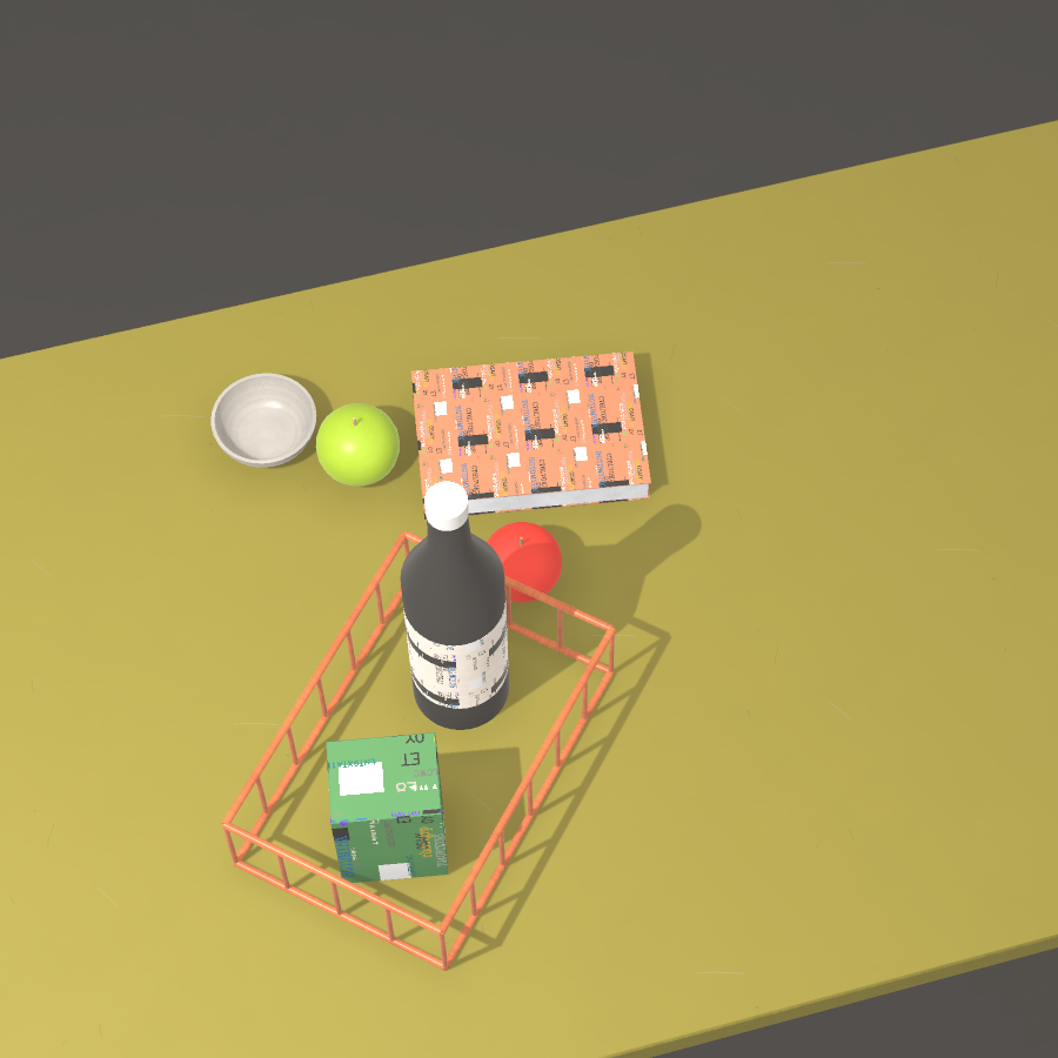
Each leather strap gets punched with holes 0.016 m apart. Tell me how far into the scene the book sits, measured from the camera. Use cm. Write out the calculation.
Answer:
True size: about 18.5 cm
Edges: (417, 445), (642, 425)
Apparent size = sqrt((642 - 417)^2 + (445 - 425)^2) = 226 px
Focal length: about 2640 px
Depth = focal length * true size / apparent size = 2640 * 18.5 / 226 = 216.1 cm
